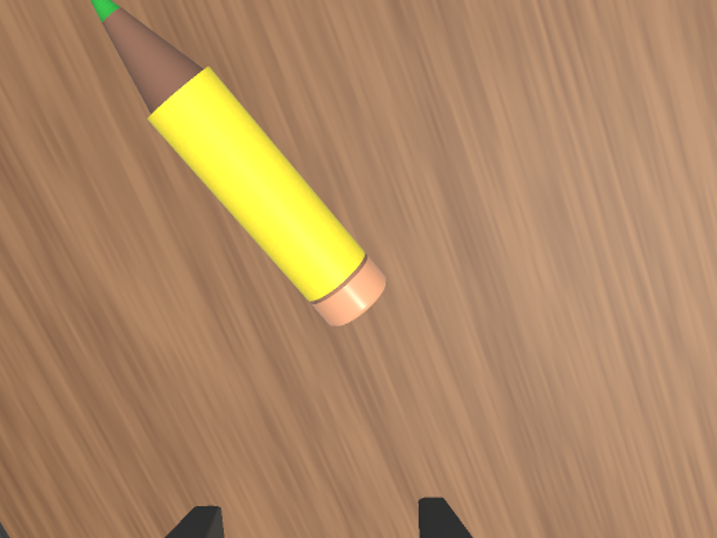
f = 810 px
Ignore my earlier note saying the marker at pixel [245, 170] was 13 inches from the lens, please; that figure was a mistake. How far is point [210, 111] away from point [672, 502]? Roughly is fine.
6 inches
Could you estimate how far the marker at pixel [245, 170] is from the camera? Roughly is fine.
7 inches
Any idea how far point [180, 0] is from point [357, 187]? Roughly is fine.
2 inches
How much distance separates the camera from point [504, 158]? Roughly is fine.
7 inches
